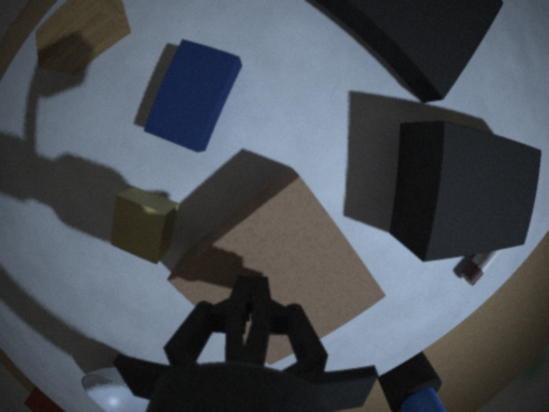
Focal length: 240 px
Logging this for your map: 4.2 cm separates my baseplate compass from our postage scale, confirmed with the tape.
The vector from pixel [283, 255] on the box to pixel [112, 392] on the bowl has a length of 34.1 cm.
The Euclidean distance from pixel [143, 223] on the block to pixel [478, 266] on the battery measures 30 cm.
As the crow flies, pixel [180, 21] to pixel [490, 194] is 25.2 cm.
